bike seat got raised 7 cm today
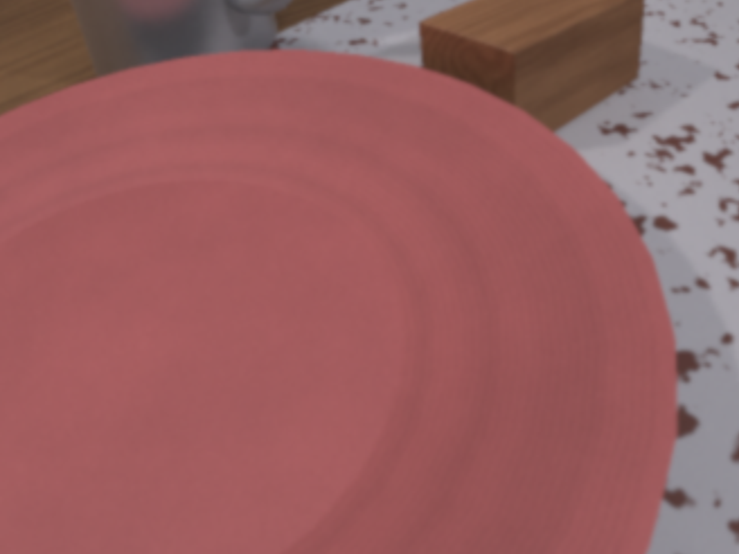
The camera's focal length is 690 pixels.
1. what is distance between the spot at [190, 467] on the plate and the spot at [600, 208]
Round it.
roughly 9 cm
